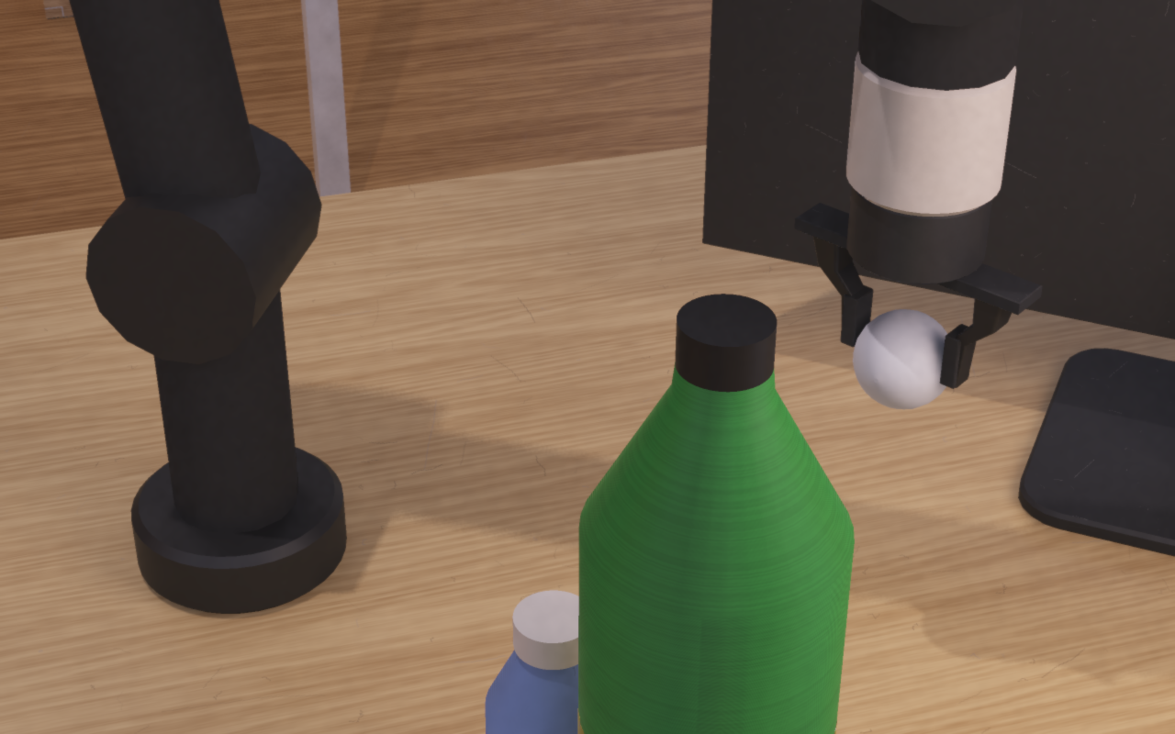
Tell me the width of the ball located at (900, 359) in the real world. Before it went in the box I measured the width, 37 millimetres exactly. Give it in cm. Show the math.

Actual size ≈ 3.7 cm (given)
Answer: 3.7 cm
